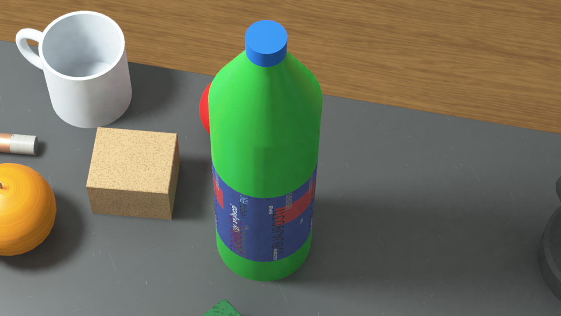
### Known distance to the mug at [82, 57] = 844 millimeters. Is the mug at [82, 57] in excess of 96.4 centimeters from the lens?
No

